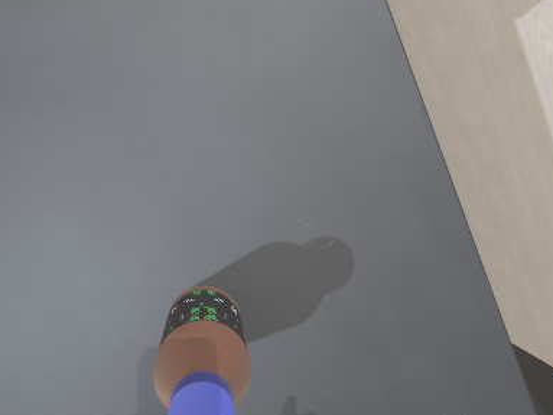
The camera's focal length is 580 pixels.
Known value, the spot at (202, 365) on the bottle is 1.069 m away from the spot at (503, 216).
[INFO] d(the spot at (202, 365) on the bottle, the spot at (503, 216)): 1.069 m
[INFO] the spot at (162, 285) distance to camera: 0.476 m
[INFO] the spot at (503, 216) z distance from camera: 1.249 m
